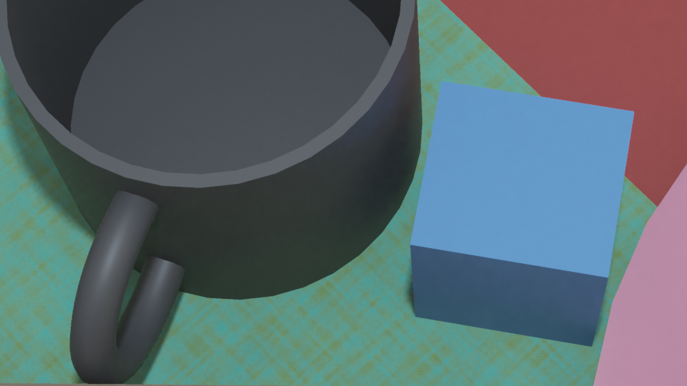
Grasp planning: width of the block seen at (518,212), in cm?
4.3 cm
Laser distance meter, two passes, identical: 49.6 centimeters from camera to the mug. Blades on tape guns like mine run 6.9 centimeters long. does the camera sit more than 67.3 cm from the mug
Nope
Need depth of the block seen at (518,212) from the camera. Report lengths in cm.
42.8 cm
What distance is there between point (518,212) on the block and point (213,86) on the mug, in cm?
10.4 cm
